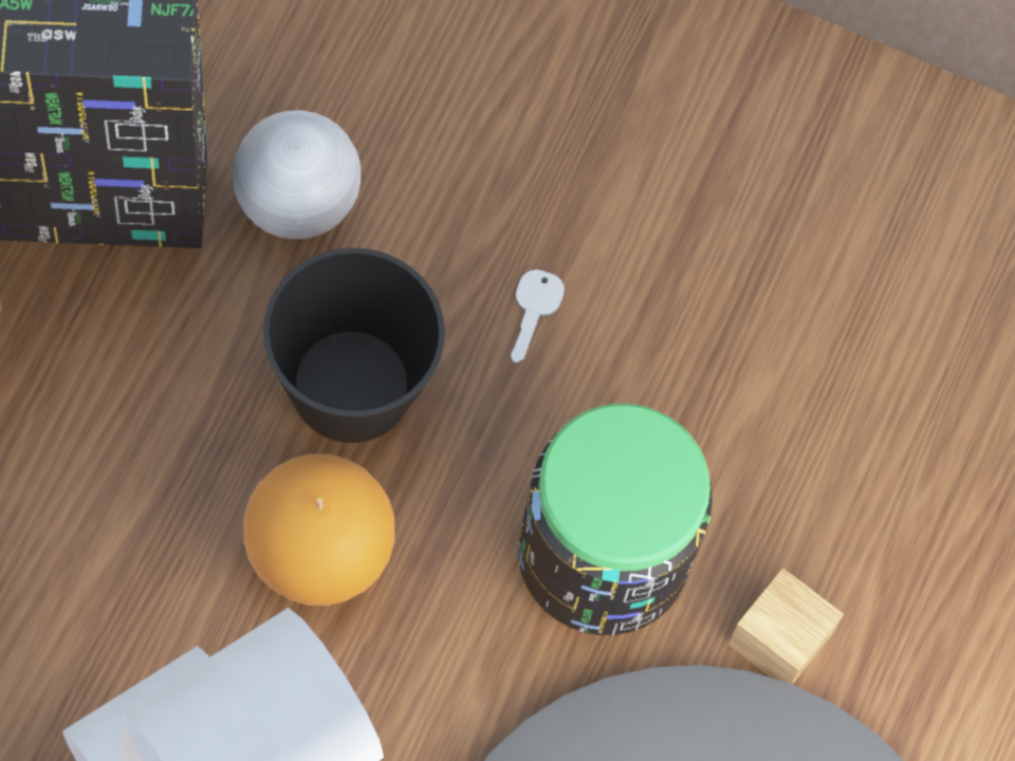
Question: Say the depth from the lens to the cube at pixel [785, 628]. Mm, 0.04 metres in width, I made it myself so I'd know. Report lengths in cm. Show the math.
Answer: True size = 4.0 cm, as given
Opposite edges: (753, 605), (816, 653)
Size in pixels = sqrt((816 - 753)^2 + (653 - 605)^2) = 79 px
Focal length ≈ 3130 px
Depth = focal length * true size / size in pixels = 3130 * 4.0 / 79 = 158.5 cm
